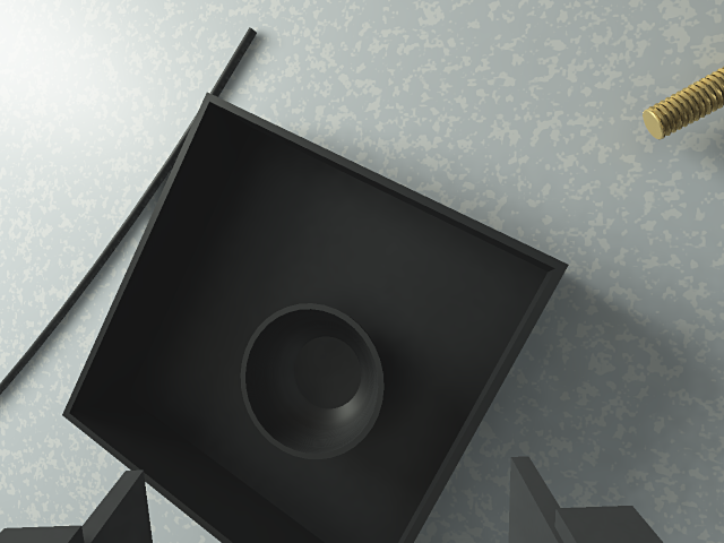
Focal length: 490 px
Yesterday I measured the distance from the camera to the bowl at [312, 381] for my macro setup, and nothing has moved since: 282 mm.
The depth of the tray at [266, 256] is 298 mm.
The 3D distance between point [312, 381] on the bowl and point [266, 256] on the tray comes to 80 mm.
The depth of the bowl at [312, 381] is 282 mm.
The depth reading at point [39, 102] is 359 mm.
